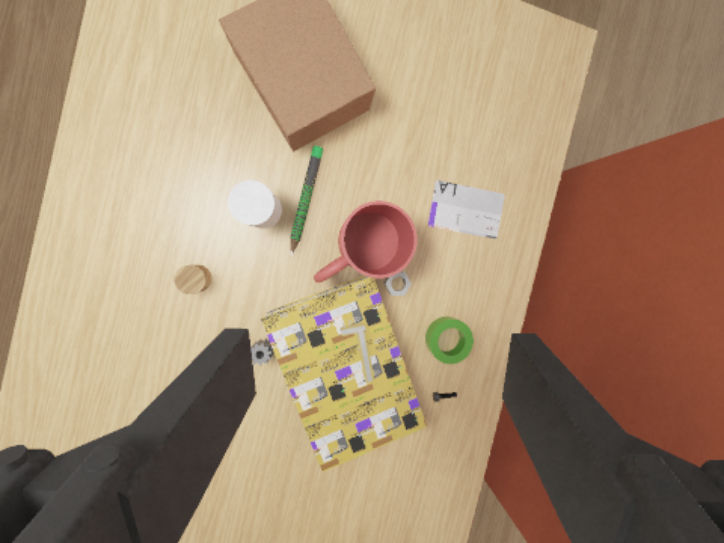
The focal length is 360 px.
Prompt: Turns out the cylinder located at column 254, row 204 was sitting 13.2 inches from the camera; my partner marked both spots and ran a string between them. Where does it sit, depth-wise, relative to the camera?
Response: 13.2 inches

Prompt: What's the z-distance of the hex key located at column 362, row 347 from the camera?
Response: 14.5 inches

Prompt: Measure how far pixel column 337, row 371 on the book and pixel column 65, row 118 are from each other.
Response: 14.5 inches

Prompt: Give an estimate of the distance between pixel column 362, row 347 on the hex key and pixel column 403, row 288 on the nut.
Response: 3.2 inches

